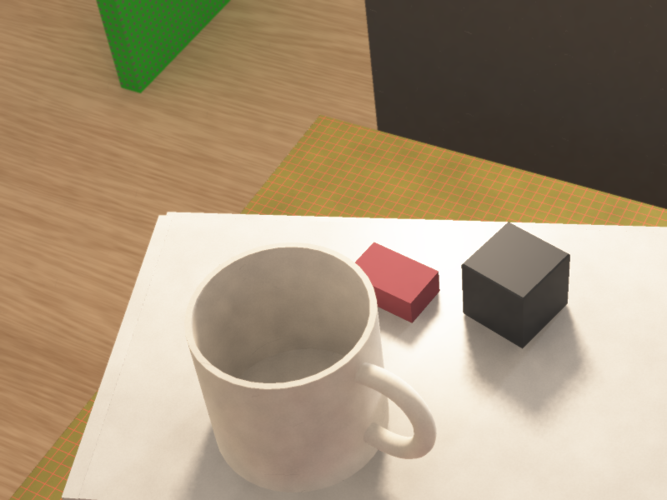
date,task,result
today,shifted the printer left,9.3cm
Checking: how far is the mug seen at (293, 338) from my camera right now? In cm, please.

roughly 61.6 cm

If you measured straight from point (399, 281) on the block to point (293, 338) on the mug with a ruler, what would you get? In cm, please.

roughly 6.4 cm

